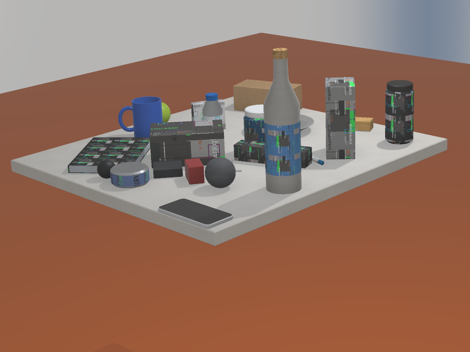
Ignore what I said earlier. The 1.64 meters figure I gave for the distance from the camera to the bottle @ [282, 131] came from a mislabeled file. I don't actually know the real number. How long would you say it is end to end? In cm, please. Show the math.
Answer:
Depth: about 208.5 cm
Opposite edges: (280, 48), (283, 194)
Size in pixels = sqrt((283 - 280)^2 + (194 - 48)^2) = 146 px
Focal length: about 1010 px
Physical size = depth * size in pixels / focal length = 208.5 * 146 / 1010 = 30.1 cm
